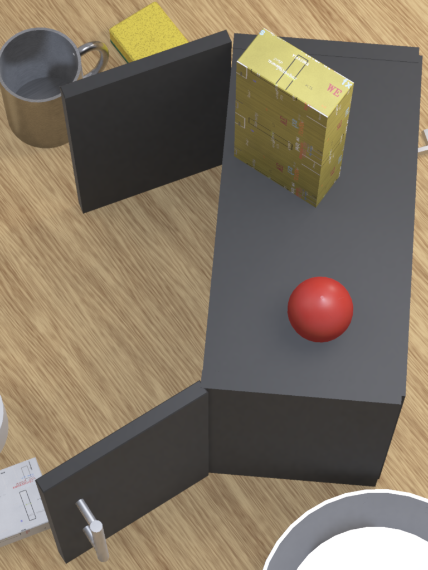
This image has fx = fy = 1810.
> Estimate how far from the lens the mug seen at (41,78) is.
Roughly 1.96 m from the viewpoint.
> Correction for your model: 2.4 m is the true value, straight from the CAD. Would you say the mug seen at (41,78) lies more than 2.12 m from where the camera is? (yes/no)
yes
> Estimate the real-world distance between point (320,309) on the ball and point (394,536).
0.42 m
